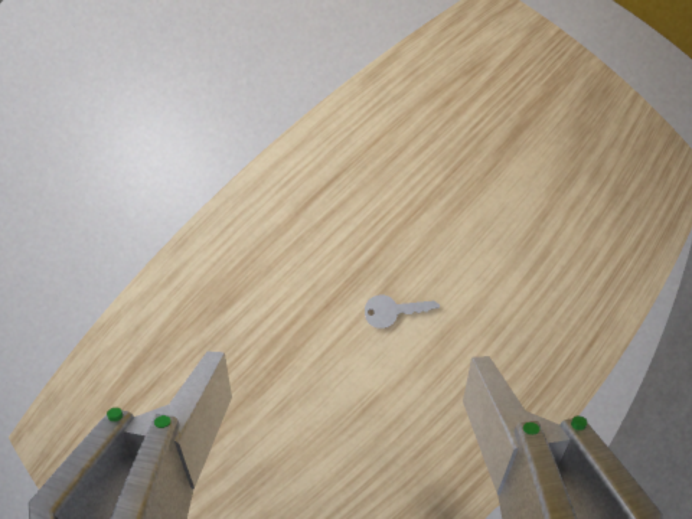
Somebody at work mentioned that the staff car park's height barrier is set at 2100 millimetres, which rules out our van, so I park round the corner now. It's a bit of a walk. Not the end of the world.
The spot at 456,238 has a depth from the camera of 236 millimetres.
